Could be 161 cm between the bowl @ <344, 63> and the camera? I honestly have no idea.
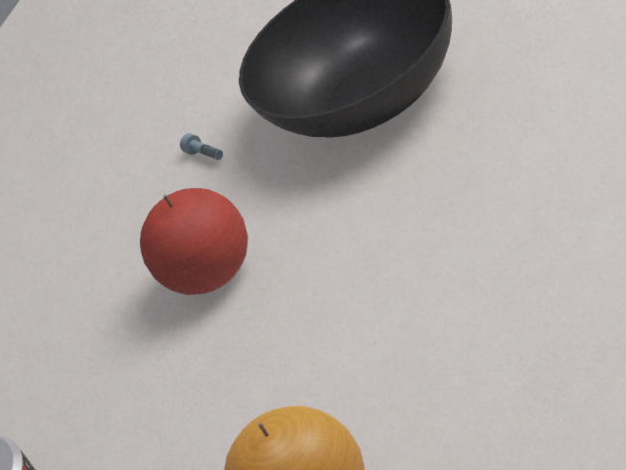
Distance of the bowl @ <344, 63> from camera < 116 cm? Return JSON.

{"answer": false}

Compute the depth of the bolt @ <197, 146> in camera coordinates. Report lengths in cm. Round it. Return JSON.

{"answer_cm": 147}

